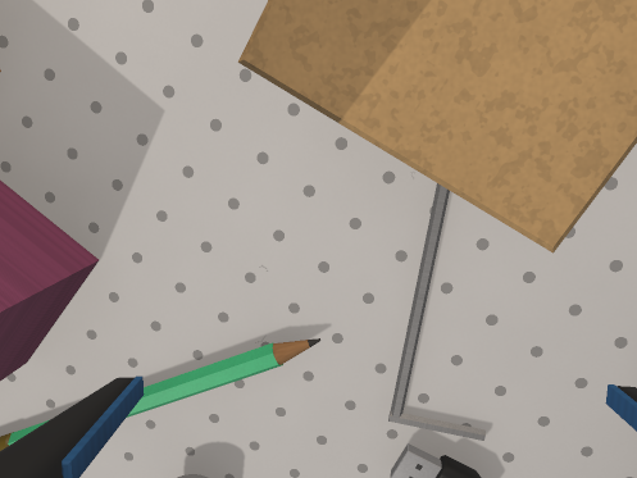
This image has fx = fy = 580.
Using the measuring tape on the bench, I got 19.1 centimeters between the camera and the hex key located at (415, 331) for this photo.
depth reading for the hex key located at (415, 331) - 19.1 centimeters.
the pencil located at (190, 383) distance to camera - 20.3 centimeters.
